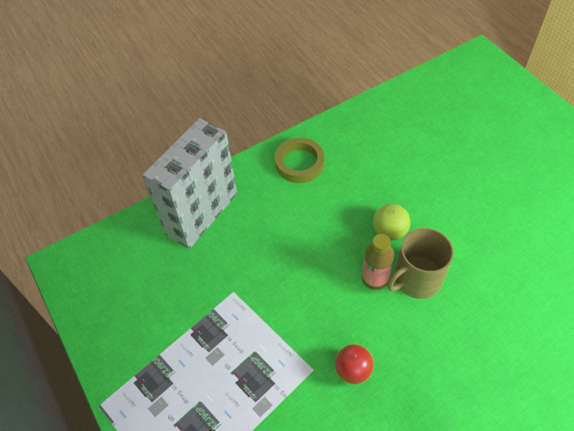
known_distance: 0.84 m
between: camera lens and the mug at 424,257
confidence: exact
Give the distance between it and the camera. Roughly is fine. 0.84 m
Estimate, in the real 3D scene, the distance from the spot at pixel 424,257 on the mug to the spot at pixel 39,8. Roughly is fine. 1.8 m
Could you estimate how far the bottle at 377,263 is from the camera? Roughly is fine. 0.76 m
